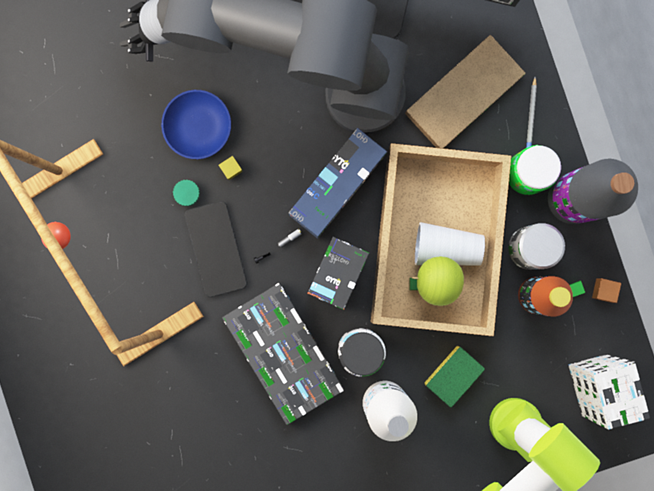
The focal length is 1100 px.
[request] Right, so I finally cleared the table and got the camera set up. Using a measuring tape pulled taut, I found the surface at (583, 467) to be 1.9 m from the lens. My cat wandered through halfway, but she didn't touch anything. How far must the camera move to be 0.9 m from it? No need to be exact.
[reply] 1 m
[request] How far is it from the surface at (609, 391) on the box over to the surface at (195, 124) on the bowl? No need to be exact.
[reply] 1 m
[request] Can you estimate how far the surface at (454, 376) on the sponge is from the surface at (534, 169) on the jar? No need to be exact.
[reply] 0.5 m
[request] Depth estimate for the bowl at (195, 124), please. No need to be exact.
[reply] 2.4 m
